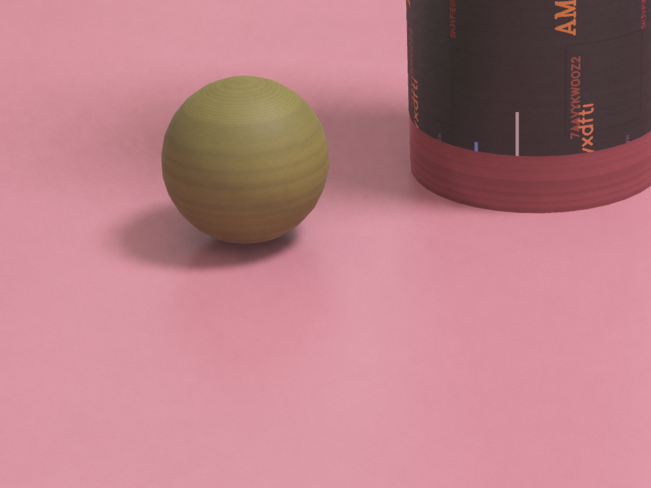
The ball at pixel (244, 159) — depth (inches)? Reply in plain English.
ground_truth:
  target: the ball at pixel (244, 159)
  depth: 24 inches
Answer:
The camera is 24 inches from the ball at pixel (244, 159).
